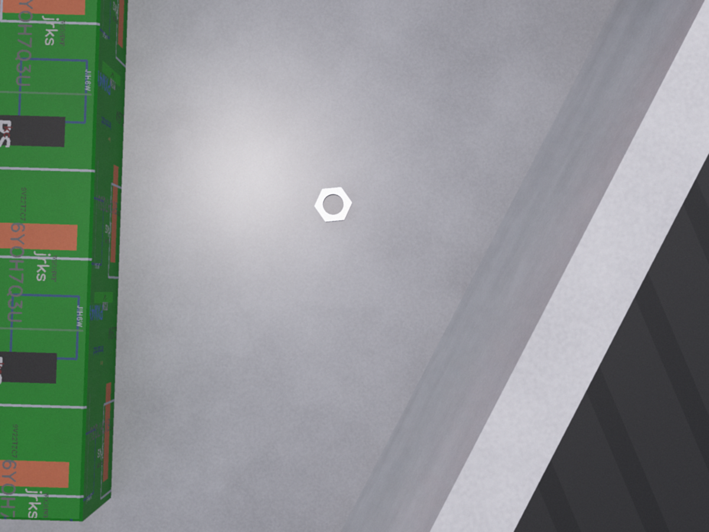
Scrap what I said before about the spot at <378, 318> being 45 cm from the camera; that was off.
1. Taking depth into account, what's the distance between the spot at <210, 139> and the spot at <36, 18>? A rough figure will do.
6 cm
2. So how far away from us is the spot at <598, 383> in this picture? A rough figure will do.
37 cm
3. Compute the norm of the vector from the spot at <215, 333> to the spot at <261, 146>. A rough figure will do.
6 cm
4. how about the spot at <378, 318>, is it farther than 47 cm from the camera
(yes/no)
no
